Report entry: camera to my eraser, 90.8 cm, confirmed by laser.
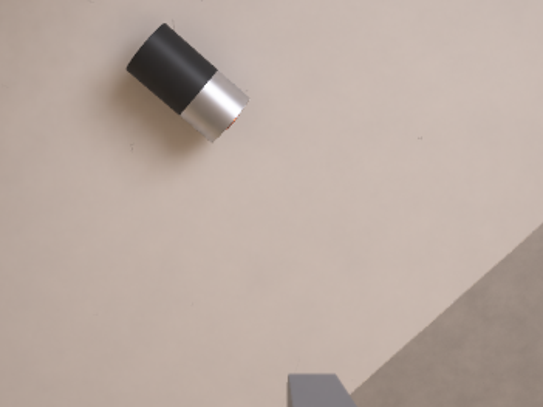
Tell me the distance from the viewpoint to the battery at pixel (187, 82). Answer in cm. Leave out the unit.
34.2
